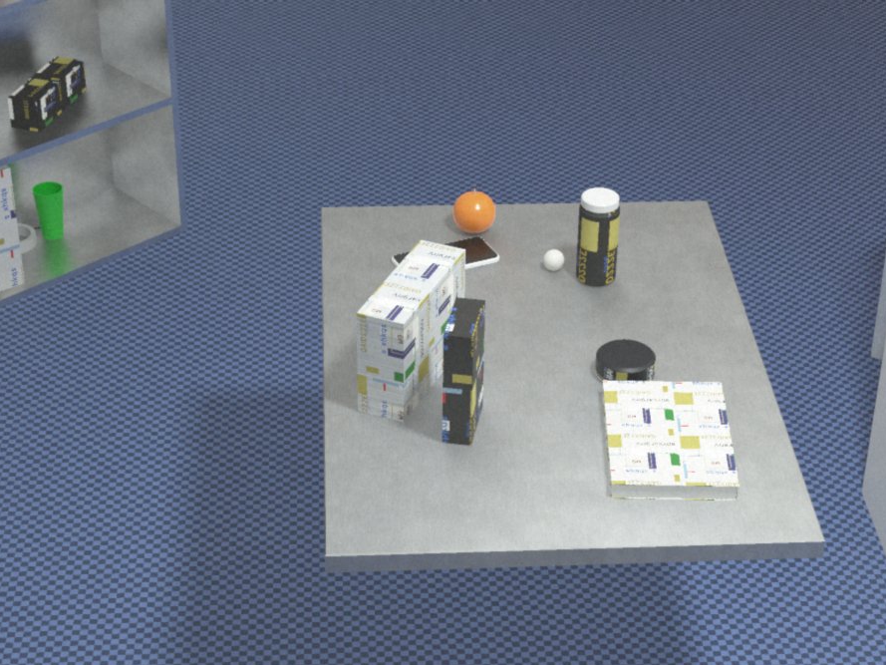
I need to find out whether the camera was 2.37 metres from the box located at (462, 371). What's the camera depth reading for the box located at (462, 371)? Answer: 2.62 metres
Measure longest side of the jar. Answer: 0.15 metres
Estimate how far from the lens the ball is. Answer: 3.05 metres
